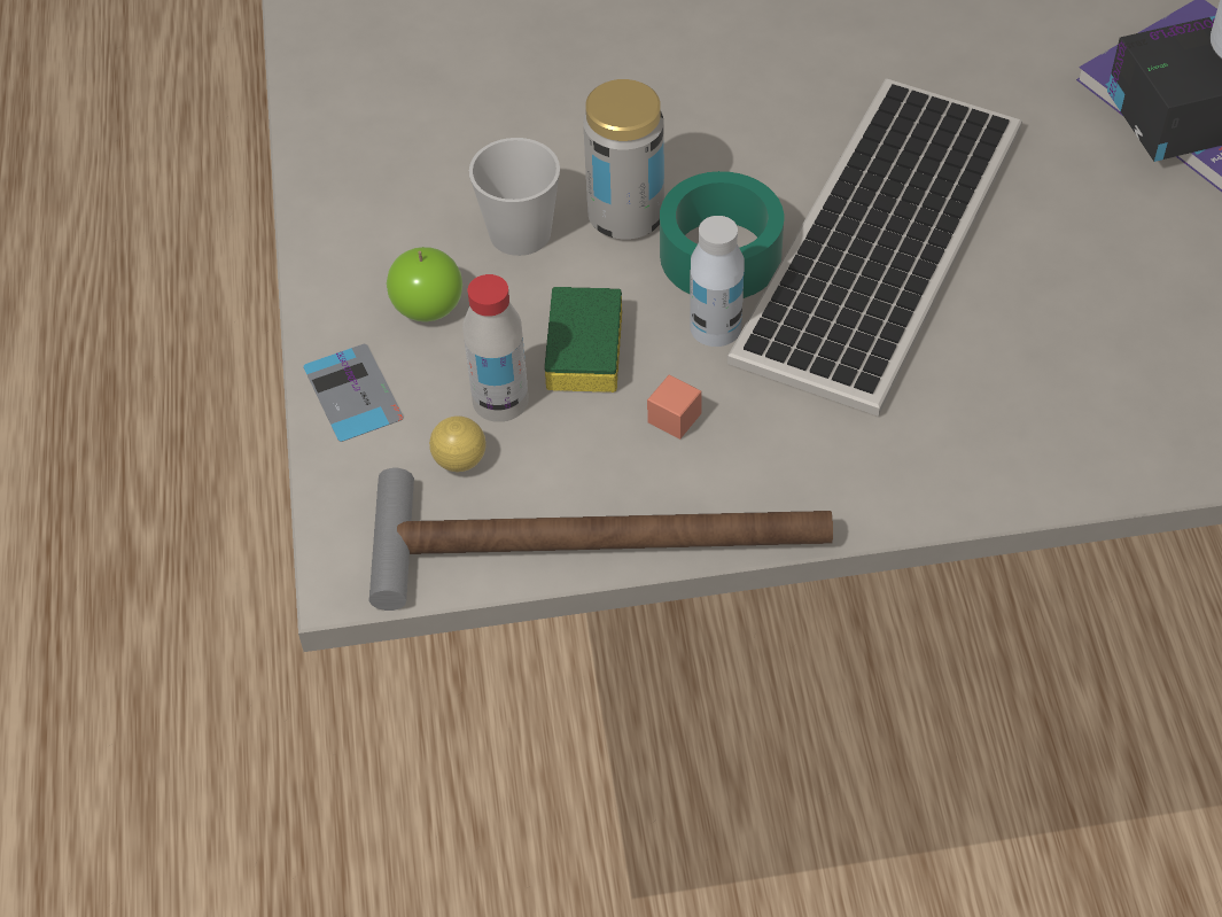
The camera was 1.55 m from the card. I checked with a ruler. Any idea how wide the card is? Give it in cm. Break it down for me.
Distance ≈ 155.0 cm (your figure)
Endpoints: (323, 406), (383, 377)
Size in pixels = √((383 - 323)² + (406 - 377)²) = 67 px
Focal length ≈ 1960 px
Real size = distance · size in pixels / focal length = 155.0 · 67 / 1960 = 5.3 cm
